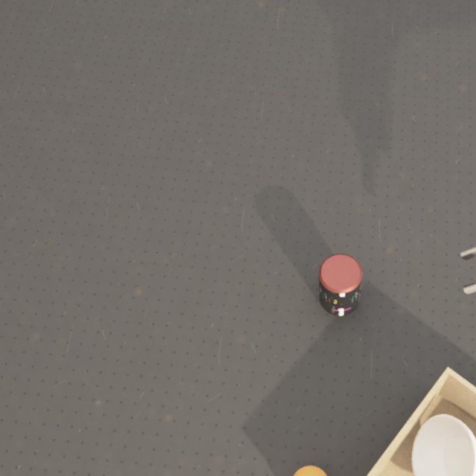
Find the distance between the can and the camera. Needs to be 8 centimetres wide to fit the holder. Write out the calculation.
Actual span ≈ 7.0 cm
Edges: (319, 284), (361, 284)
Apparent span = 361 − 319 = 42 px
Focal length ≈ 670 px
Depth = focal length × actual span / apparent span = 670 × 7.0 / 42 = 111.7 cm
